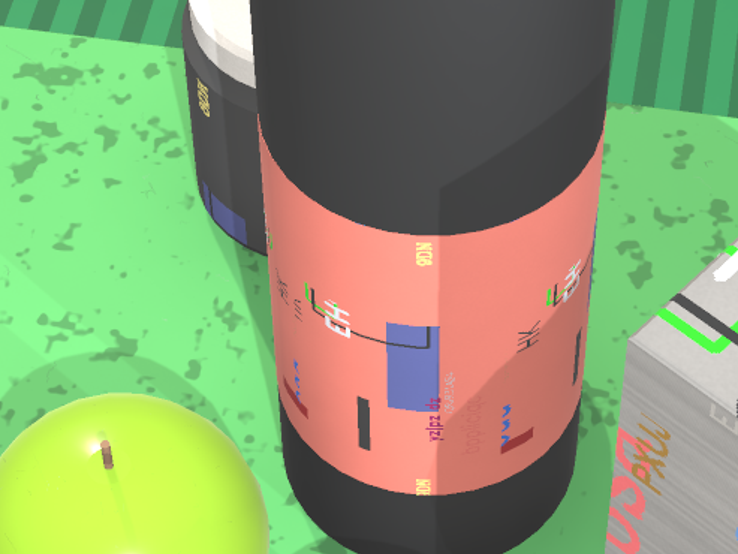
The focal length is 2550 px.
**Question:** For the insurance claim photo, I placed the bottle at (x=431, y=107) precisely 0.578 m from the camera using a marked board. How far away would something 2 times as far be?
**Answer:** It works out to 1.156 m.

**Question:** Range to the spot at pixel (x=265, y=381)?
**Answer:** Along the camera's viewing axis, the spot at pixel (x=265, y=381) is 0.78 m out.

